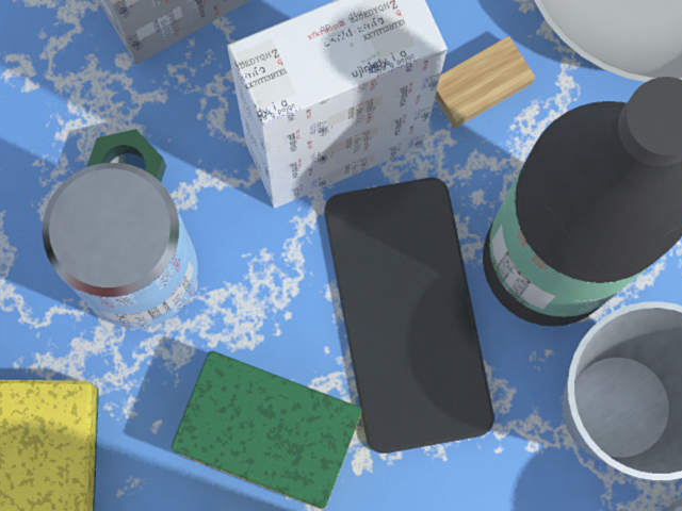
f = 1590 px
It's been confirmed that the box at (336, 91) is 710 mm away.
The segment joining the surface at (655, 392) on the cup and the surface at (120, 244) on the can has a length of 307 mm.
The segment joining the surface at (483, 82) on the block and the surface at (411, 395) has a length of 178 mm.
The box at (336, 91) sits 710 mm from the camera.
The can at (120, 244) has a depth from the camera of 757 mm.
